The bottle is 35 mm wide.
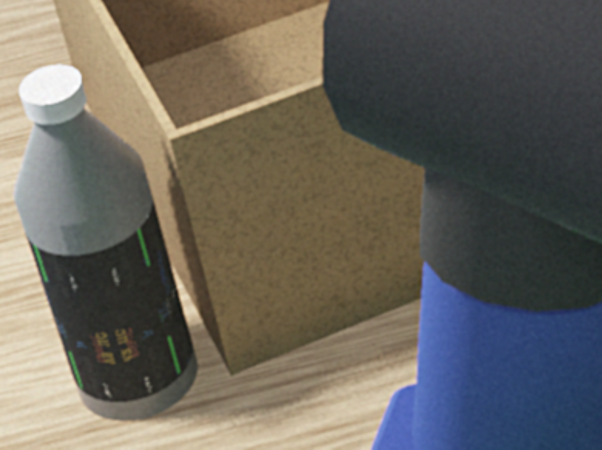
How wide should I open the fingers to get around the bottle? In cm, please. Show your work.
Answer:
True span ≈ 3.5 cm (your figure)
So the width is 3.5 cm.
